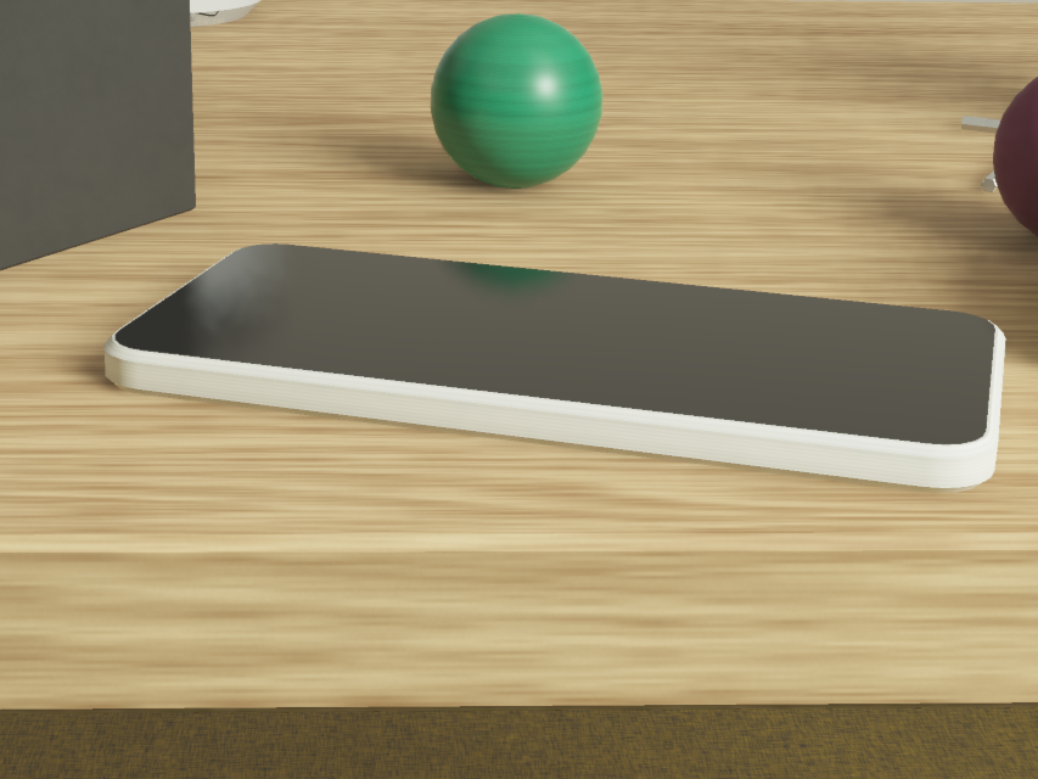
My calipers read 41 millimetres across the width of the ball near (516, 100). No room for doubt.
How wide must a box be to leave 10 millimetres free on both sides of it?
61 millimetres

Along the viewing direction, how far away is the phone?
328 millimetres

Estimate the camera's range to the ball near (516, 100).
449 millimetres

